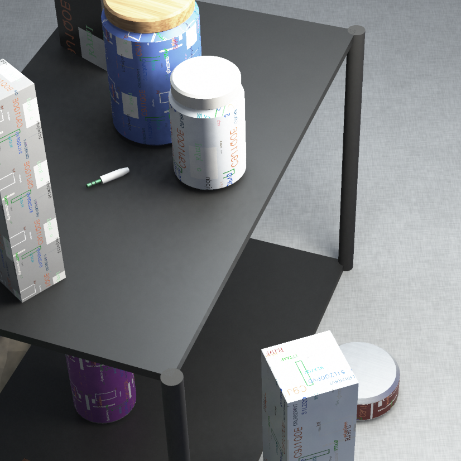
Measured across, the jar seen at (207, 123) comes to 6.2 centimetres.
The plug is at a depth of 114.7 centimetres.
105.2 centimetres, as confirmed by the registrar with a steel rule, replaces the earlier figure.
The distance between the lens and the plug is 105.2 centimetres.
